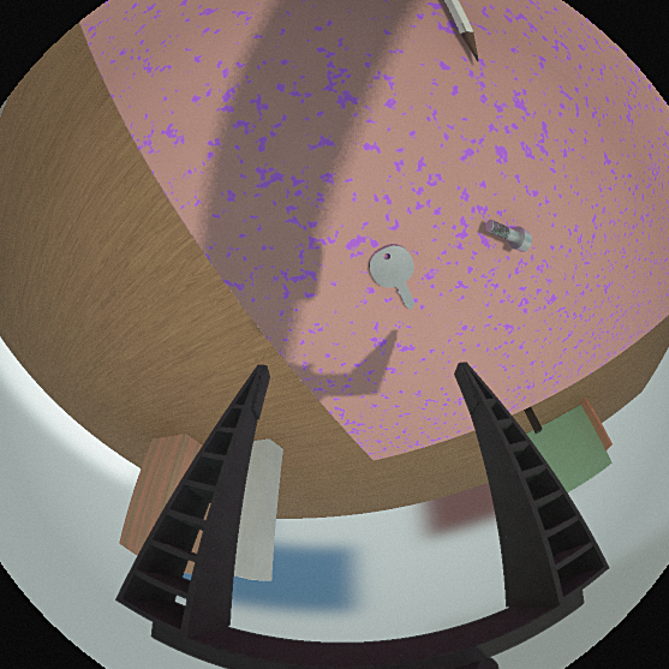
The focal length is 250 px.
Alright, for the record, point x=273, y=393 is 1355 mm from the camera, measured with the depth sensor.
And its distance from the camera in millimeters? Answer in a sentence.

That's given as 1355 mm.

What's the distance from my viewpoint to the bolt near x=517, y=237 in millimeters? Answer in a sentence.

It's 109 mm away.

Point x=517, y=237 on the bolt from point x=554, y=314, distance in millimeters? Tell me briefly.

99 mm

